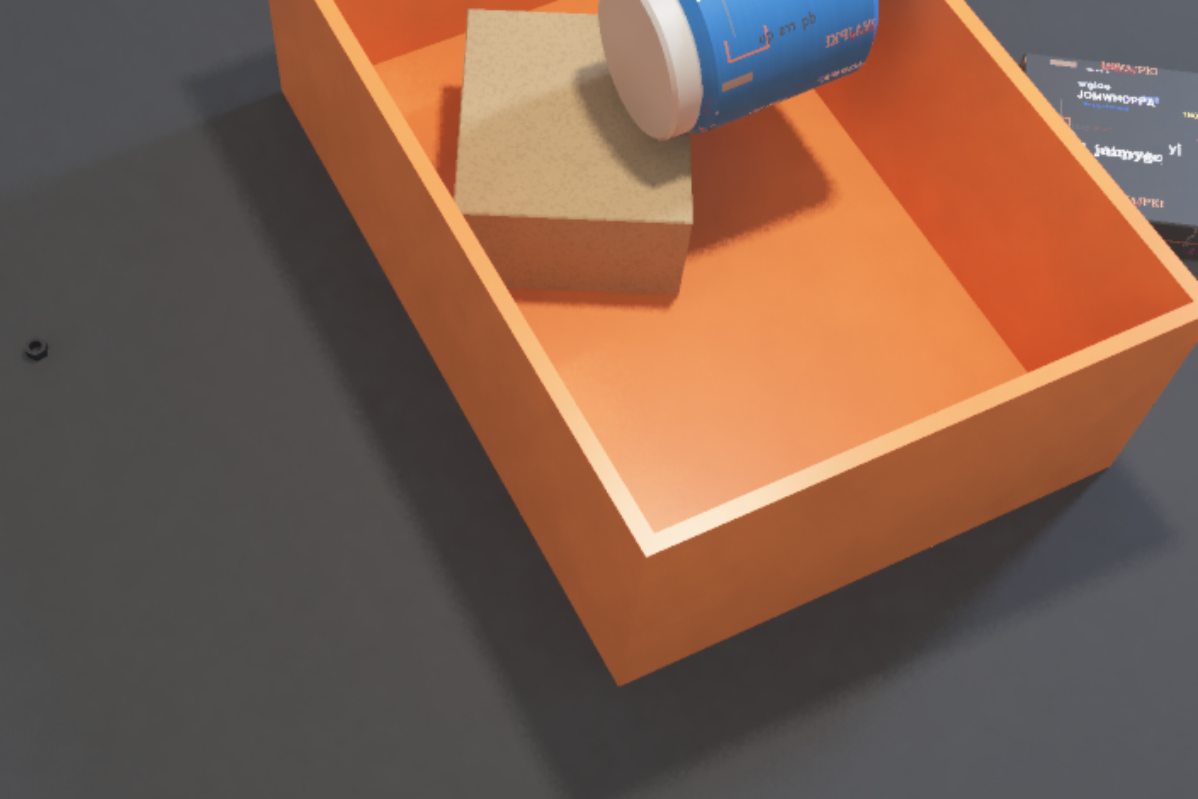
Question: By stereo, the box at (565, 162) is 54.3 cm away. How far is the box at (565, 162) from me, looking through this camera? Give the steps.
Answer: Depth ≈ 54.3 cm (your figure)
There's nothing to calculate: the depth is 54.3 cm.
